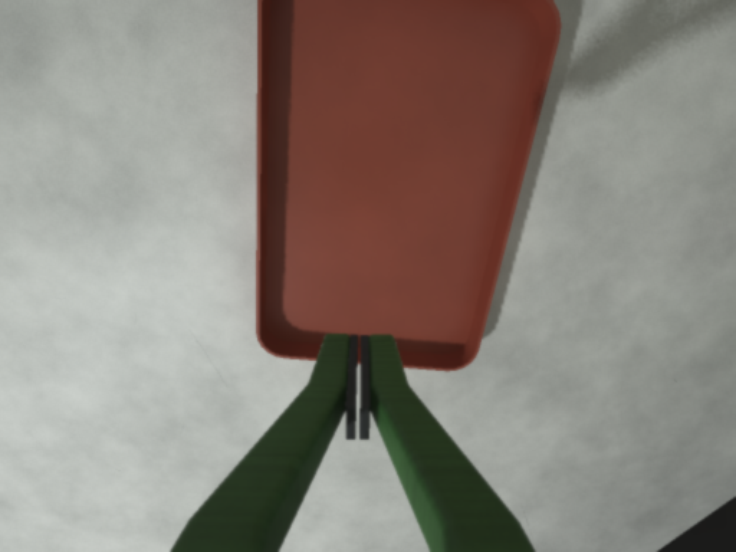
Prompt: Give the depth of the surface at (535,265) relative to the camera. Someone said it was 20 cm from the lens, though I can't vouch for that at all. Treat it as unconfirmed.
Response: 25.1 cm.

